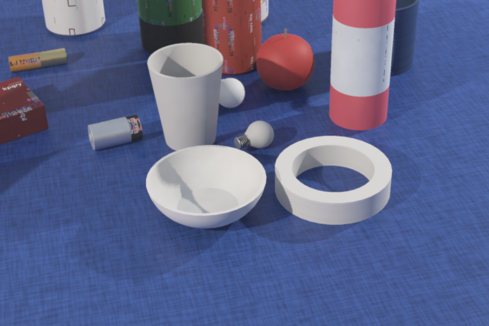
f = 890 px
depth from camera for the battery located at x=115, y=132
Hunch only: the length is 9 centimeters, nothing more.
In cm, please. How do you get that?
Real size ~ 5.3 cm
Edge pixels: (89, 138), (141, 126)
Size in pixels = sqrt((141 - 89)**2 + (138 - 126)**2) = 53 px
Distance from the camera = focal length * real size / size in pixels = 890 * 5.3 / 53 = 89.0 cm
